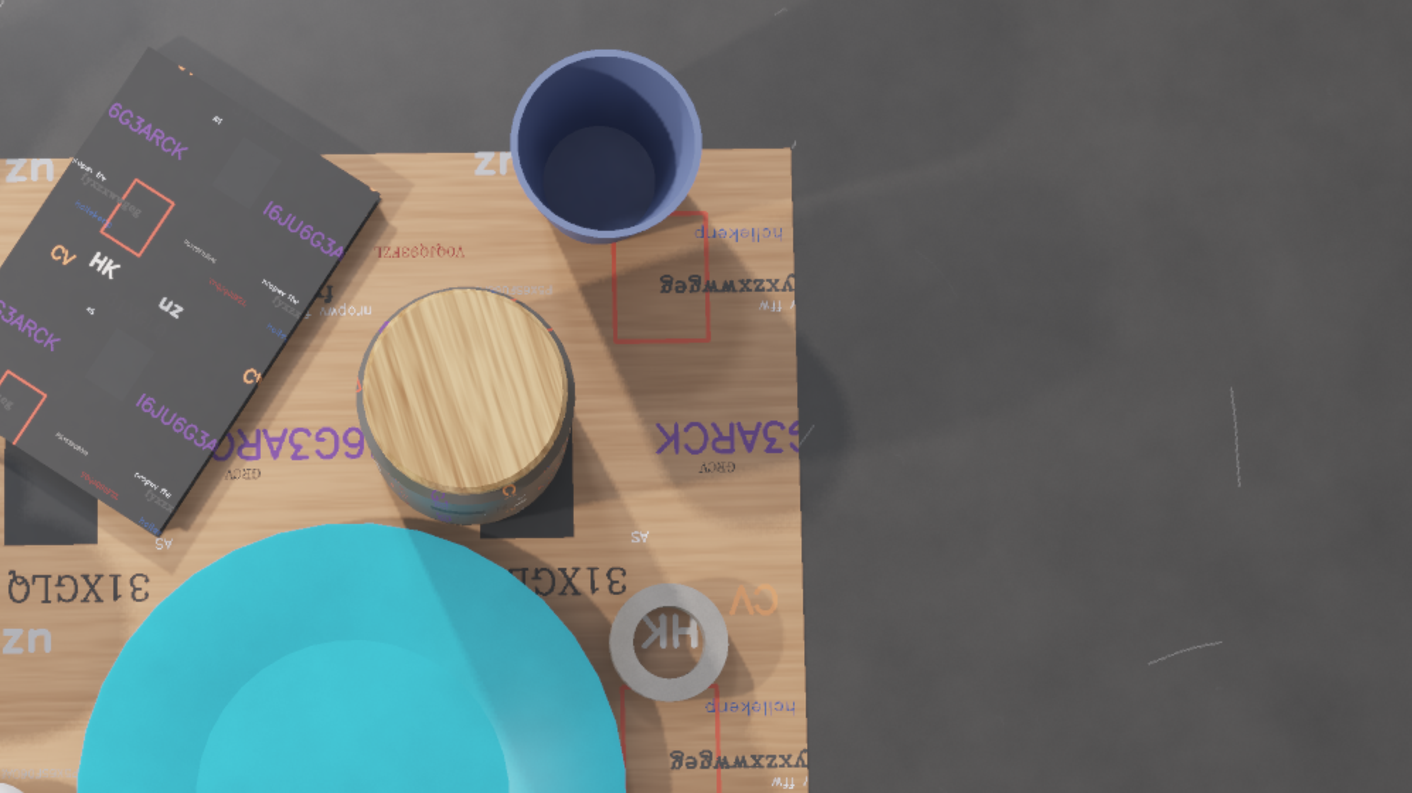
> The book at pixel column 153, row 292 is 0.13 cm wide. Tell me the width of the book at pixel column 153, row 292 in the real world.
It looks closer to 0.13 m, so I'd double-check that 0.13 cm.
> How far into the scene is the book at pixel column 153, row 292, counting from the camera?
1.43 m.
